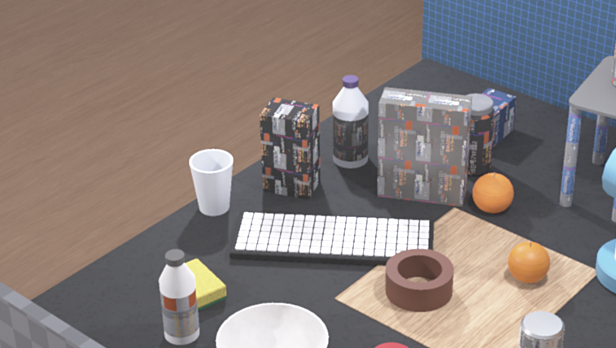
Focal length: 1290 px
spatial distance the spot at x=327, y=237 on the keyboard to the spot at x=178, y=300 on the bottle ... 0.4 meters
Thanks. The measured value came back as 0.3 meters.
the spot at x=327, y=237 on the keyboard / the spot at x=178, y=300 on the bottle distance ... 0.3 meters
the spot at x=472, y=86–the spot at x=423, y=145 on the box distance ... 0.4 meters
